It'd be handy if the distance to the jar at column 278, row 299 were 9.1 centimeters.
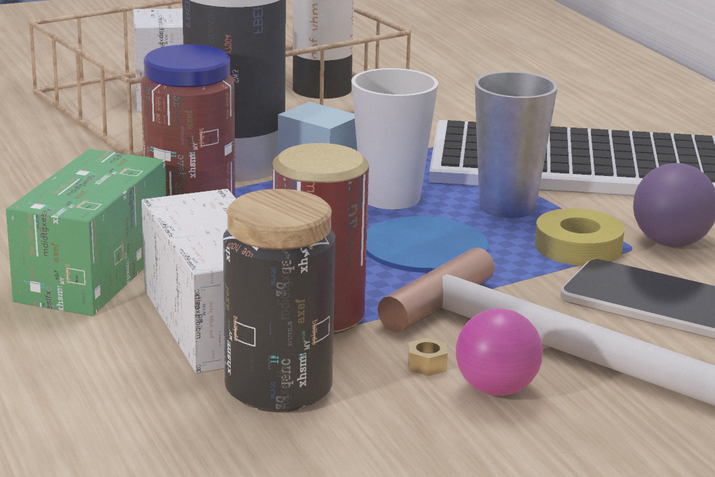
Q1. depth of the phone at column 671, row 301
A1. 113.5 centimeters.

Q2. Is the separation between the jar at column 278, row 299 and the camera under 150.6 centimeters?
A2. Yes.

